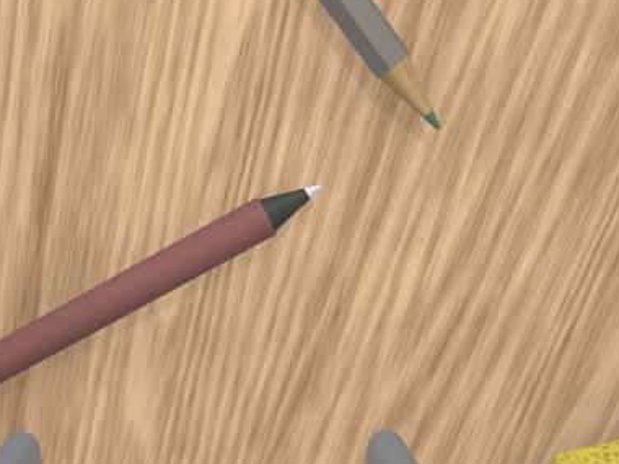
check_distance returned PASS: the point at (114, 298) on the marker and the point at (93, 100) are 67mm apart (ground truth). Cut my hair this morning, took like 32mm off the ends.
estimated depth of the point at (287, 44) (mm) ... 170
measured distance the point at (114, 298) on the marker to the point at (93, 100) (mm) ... 67
